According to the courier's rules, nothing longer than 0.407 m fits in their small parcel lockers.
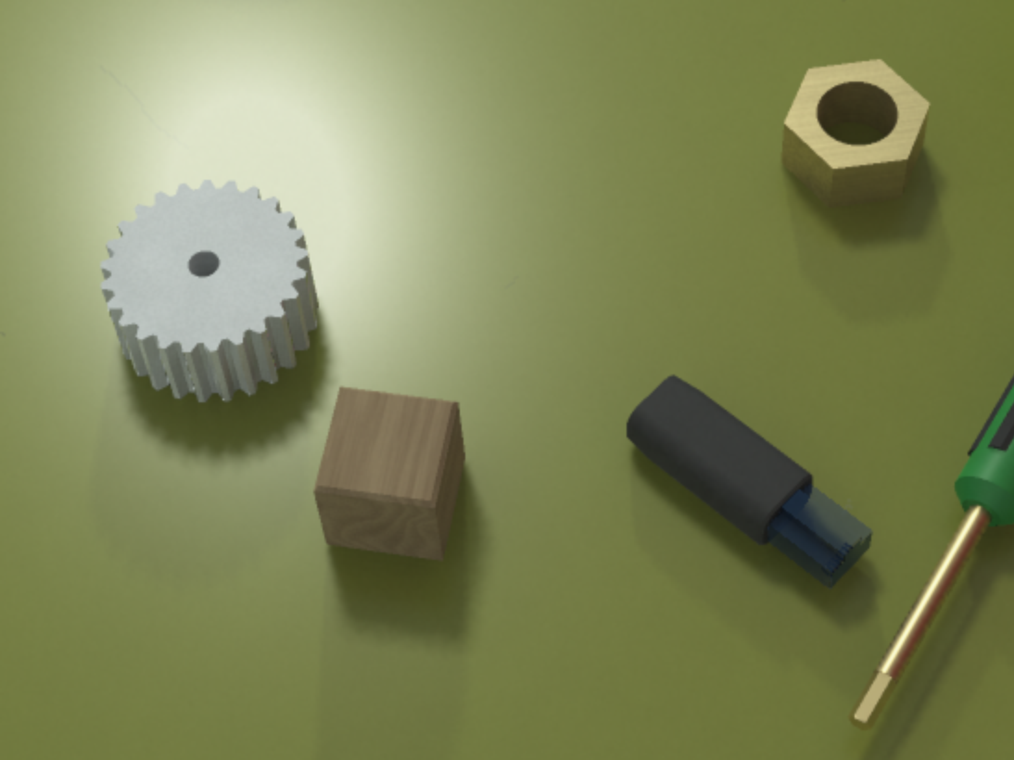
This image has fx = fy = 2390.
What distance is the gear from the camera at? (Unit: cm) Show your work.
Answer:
True size ~ 3.9 cm
Opposite edges: (112, 316), (308, 264)
Size in the image = sqrt((308 - 112)**2 + (316 - 264)**2) = 203 px
Depth = focal length * true size / size in the image = 2390 * 3.9 / 203 = 45.9 cm
